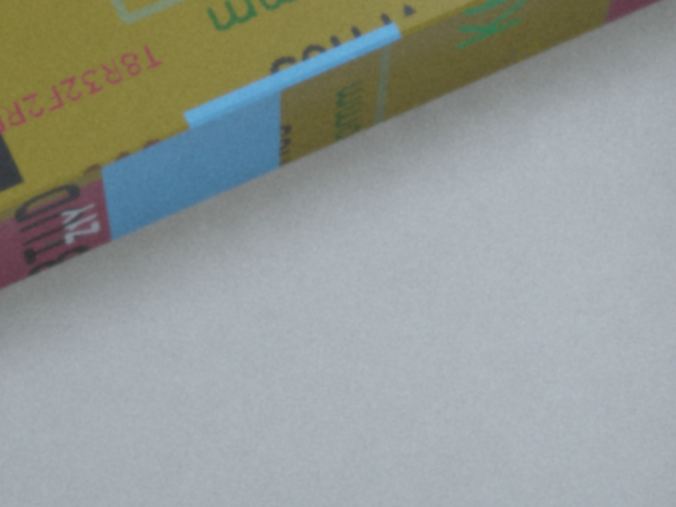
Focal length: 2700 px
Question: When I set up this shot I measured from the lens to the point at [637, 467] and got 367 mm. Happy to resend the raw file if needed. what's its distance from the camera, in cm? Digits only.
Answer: 36.7

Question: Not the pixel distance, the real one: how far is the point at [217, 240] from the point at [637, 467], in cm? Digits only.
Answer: 6.6

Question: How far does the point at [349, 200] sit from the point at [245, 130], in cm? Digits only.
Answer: 2.4

